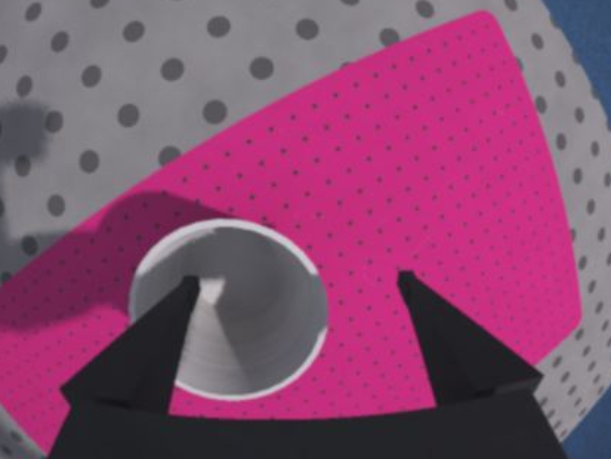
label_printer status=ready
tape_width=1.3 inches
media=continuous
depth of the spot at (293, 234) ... 9 inches
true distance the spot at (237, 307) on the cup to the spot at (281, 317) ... 1.6 inches
